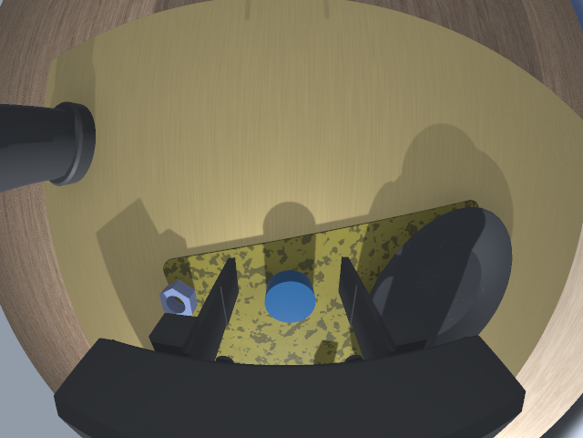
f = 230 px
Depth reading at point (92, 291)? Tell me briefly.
Approximately 21.2 cm.
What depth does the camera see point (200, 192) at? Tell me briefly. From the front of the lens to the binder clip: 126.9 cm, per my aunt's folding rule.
The depth is 18.8 cm.
